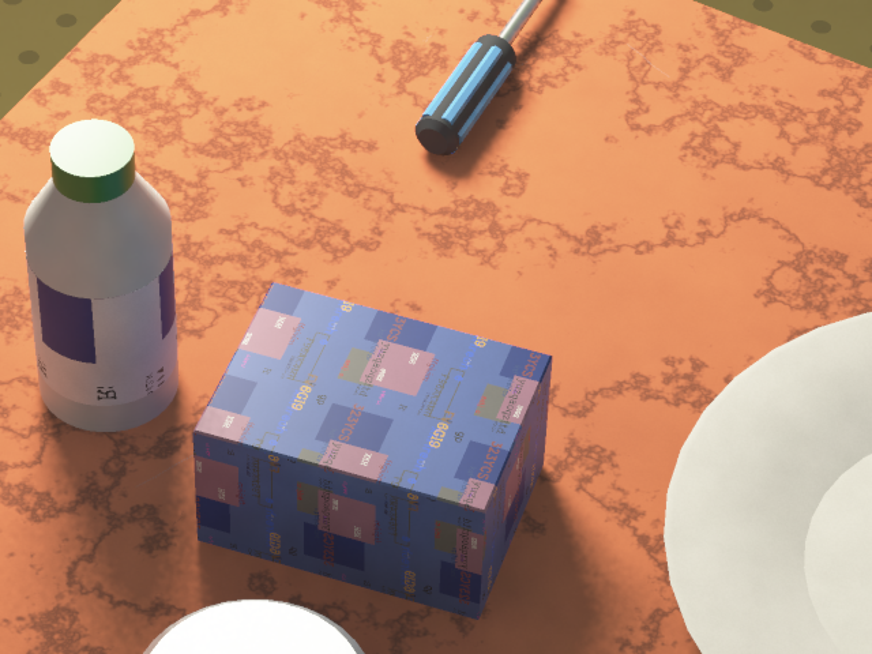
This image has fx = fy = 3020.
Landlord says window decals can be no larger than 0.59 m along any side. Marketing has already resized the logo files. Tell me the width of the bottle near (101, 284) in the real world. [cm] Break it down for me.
Distance from the camera ≈ 111.0 cm
Edges: (29, 280), (173, 271)
Span in pixels = sqrt((173 - 29)^2 + (280 - 271)^2) = 144 px
True span = distance from the camera * span in pixels / focal length = 111.0 * 144 / 3020 = 5.3 cm
